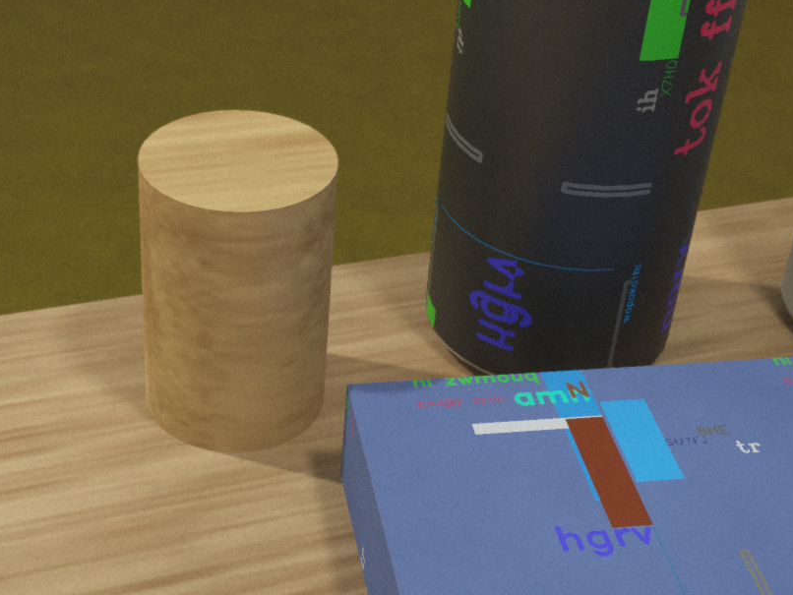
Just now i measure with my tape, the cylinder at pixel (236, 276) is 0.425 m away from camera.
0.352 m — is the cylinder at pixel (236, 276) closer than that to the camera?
nope
